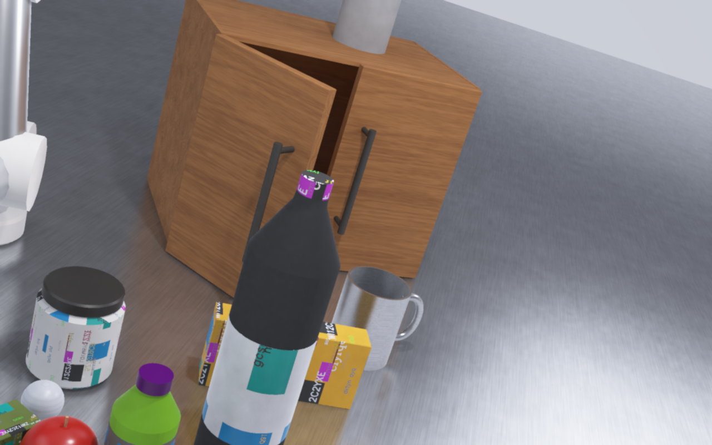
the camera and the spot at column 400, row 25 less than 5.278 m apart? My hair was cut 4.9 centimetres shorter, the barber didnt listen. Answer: yes
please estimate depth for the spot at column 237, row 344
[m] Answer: 0.81 m
